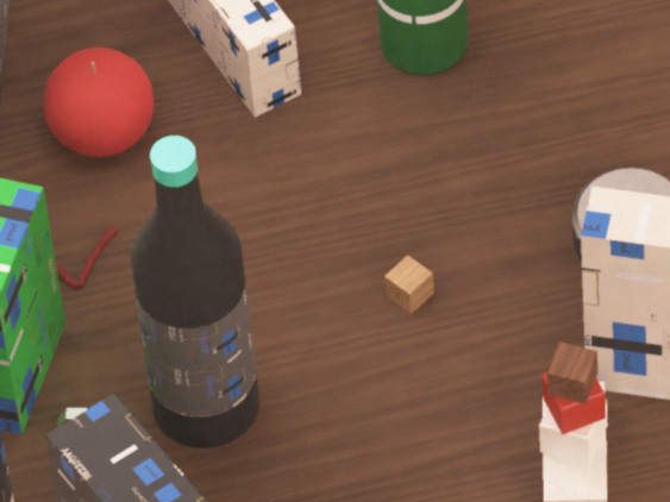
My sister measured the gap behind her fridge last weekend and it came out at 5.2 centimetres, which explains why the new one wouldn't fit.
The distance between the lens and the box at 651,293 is 389 centimetres.
